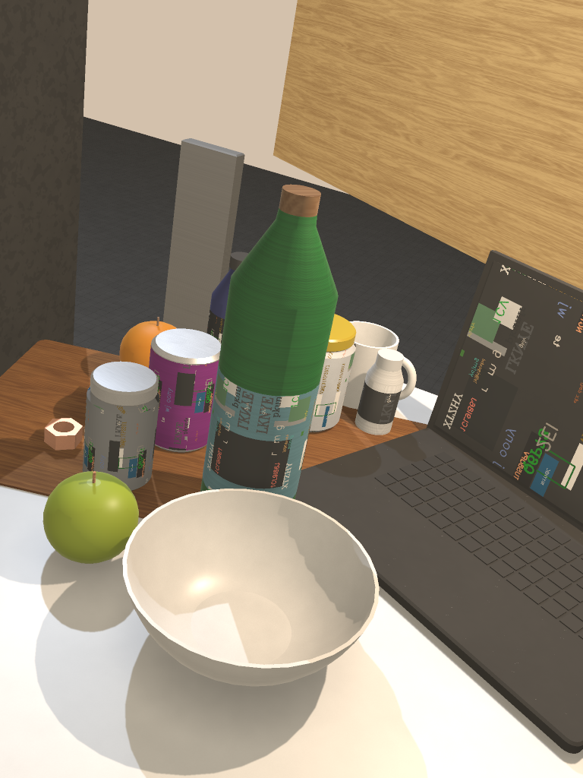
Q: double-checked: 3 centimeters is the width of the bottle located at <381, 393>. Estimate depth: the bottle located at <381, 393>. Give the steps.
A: True size ~ 3.0 cm (given)
Edges: (363, 386), (399, 396)
Size in pixels = sqrt((399 - 363)**2 + (396 - 386)**2) = 37 px
Focal length ~ 800 px
Distance = focal length * true size / size in pixels = 800 * 3.0 / 37 = 64.9 cm
